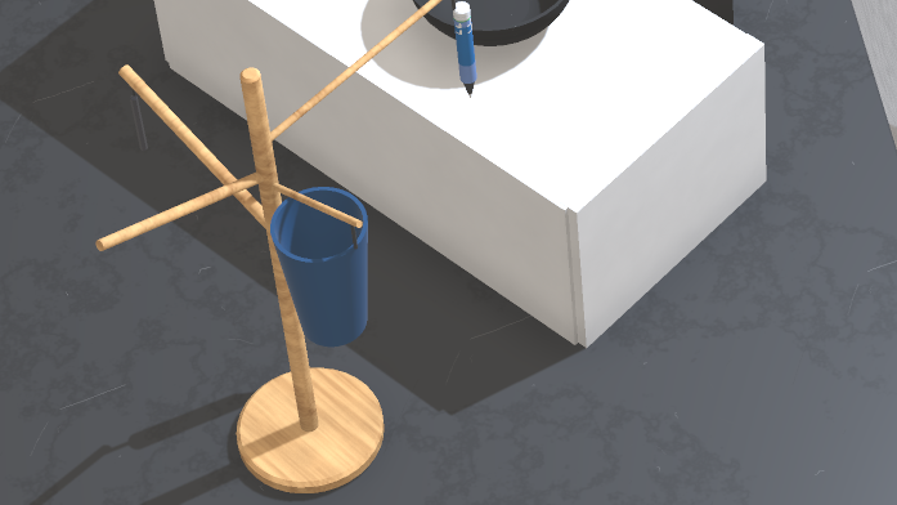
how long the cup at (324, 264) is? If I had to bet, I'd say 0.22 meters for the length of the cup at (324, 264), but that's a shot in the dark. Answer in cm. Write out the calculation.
Depth ~ 246.4 cm
Edges: (319, 187), (319, 344)
Size in pixels = 344 - 187 = 157 px
Focal length ~ 3590 px
Real size = depth * size in pixels / focal length = 246.4 * 157 / 3590 = 10.8 cm
